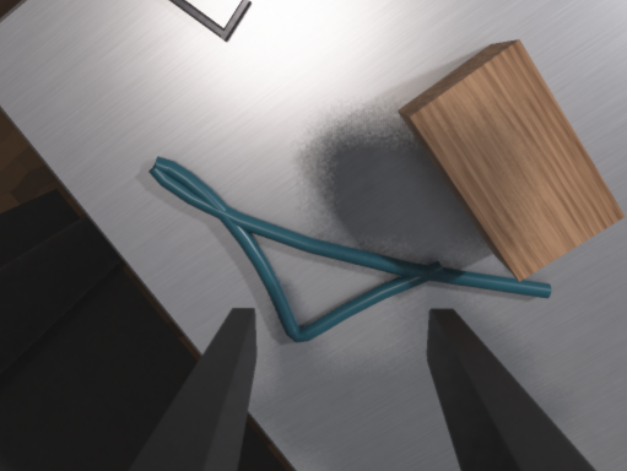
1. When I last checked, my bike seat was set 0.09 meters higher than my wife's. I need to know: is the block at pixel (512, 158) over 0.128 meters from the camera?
Yep.
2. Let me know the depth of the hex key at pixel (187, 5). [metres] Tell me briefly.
The hex key at pixel (187, 5) sits 0.202 meters from the camera.
